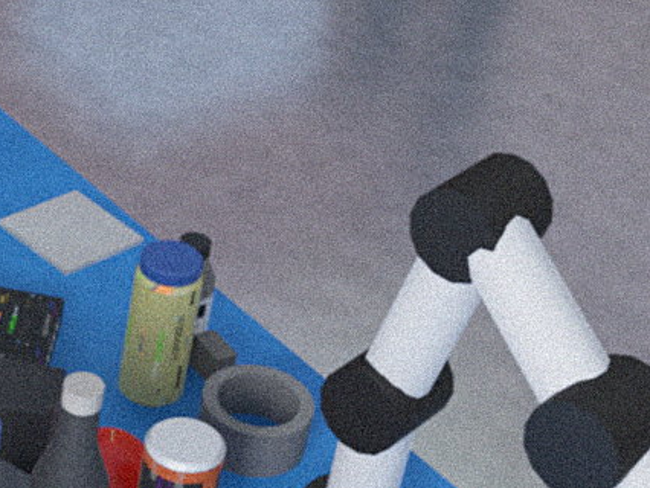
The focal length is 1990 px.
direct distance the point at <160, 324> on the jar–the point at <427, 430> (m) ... 1.35
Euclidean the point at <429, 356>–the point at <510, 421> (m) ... 1.58
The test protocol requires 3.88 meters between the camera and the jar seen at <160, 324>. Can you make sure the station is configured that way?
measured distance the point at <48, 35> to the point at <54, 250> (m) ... 1.94
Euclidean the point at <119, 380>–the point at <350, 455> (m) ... 0.28
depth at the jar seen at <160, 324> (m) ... 1.77
